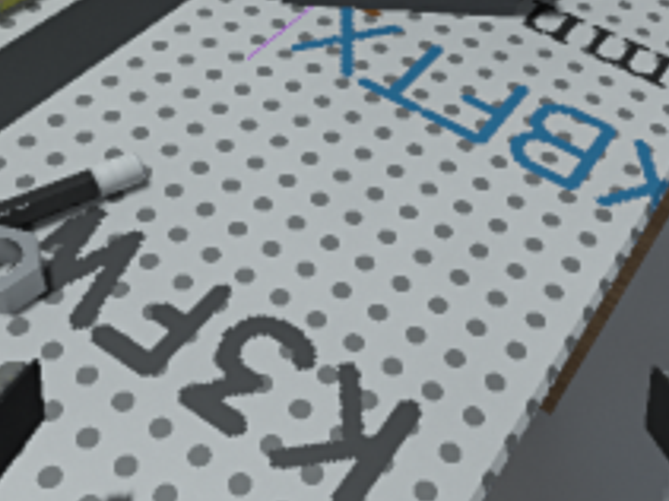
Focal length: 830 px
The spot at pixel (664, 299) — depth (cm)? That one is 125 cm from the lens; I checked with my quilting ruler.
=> 125 cm.
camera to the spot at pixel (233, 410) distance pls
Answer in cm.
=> 16 cm.
